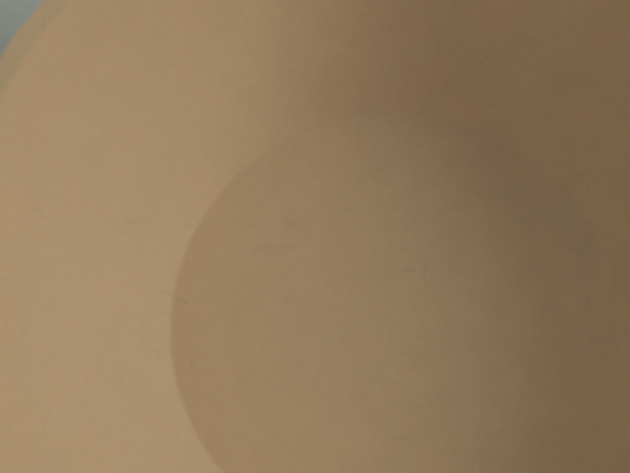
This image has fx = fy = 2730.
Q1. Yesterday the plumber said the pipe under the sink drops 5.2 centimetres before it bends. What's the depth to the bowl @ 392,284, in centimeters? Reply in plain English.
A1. Estimated at 40.3 centimeters.

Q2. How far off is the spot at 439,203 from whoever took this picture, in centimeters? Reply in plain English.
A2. Around 40.6 centimeters.

